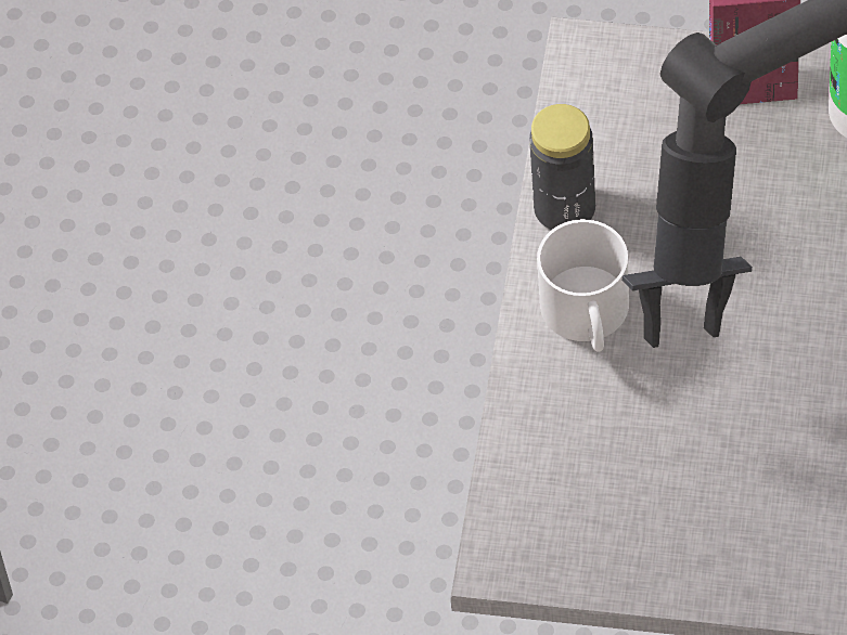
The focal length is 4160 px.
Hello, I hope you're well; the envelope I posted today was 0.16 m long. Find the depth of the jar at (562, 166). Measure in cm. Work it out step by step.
True span ≈ 6.2 cm
Endpoints: (531, 167), (593, 164)
Apparent span = √((593 − 531)² + (167 − 164)²) = 62 px
Distance from the camera = focal length × true span / apparent span = 4160 × 6.2 / 62 = 416.0 cm
